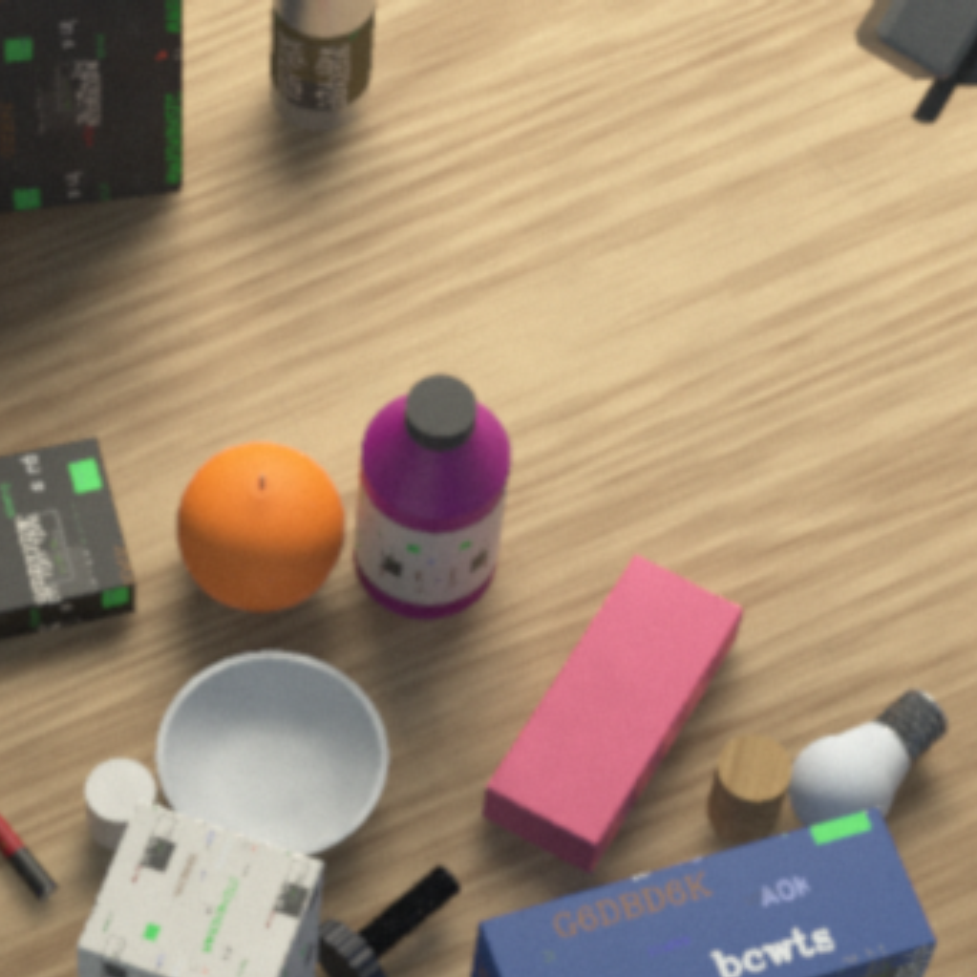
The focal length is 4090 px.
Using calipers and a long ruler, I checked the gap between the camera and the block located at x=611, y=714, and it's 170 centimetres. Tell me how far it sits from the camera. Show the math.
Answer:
Distance ≈ 170.0 cm, as given
Answer: 170.0 cm
